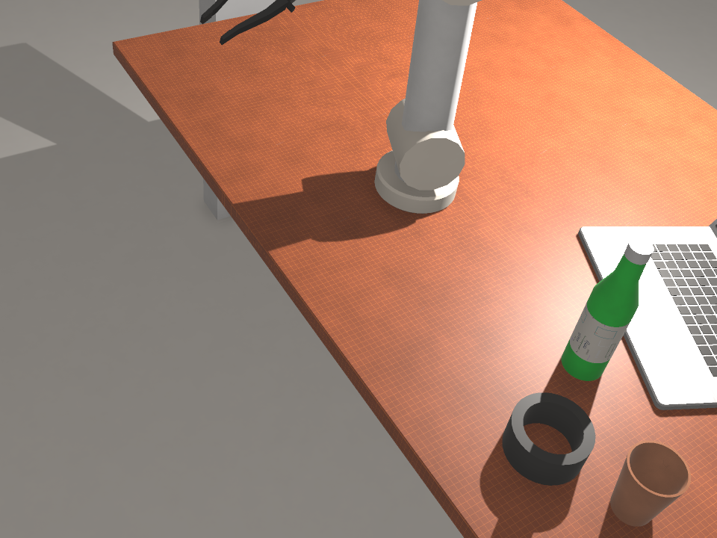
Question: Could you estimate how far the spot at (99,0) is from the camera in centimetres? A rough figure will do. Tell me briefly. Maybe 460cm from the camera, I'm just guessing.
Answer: About 335cm from the camera.

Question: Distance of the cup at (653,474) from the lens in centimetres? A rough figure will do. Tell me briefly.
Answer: It's roughly 99cm from the lens.

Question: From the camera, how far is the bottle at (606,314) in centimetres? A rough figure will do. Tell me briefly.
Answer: Around 105cm.

